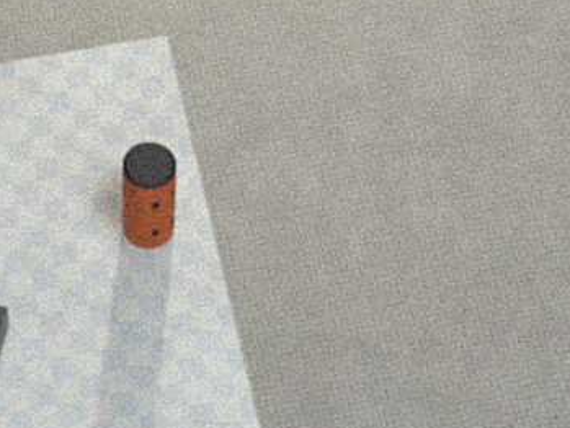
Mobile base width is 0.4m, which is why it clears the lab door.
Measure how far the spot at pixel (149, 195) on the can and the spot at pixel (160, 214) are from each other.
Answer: 0.05m.
